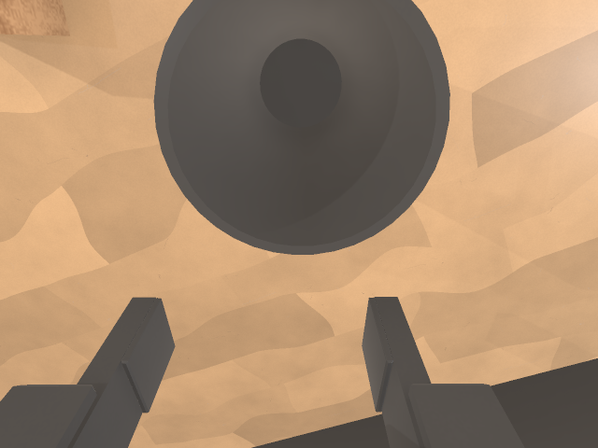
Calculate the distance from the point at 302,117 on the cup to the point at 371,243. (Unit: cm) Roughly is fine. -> 9 centimeters
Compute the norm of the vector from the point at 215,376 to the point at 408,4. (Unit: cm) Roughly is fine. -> 30 centimeters
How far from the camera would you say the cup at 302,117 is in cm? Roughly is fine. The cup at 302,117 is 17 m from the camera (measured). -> Roughly 17 centimeters. The 17 m figure must have the wrong number or unit.
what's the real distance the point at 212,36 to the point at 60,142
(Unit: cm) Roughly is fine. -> 15 centimeters
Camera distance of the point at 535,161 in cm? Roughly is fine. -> 18 centimeters
